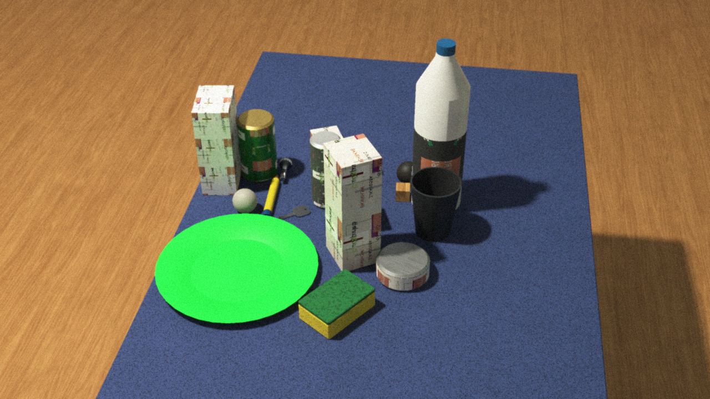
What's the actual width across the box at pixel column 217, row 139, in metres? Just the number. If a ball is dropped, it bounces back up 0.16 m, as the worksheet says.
0.08
